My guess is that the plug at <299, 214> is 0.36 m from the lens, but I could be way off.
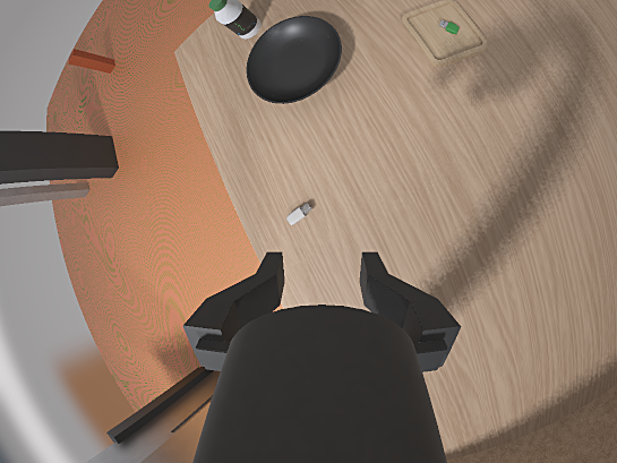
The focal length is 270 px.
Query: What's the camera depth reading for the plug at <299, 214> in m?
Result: 0.403 m.
